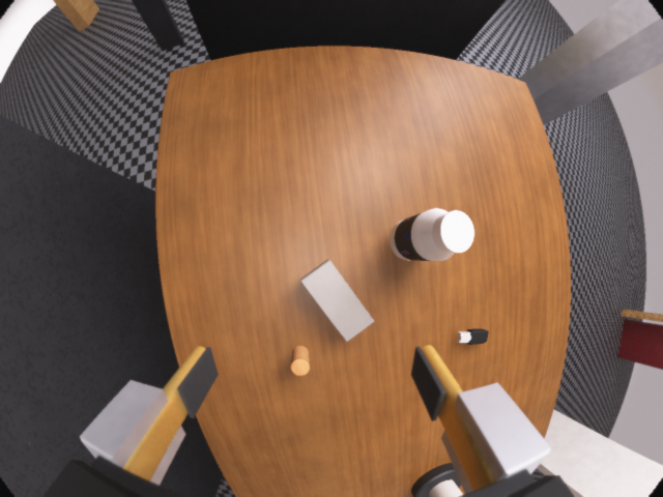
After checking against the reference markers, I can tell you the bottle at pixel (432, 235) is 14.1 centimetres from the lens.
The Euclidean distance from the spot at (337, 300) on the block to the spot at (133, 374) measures 49.4 centimetres.
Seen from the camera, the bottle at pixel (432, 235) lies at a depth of 14.1 centimetres.
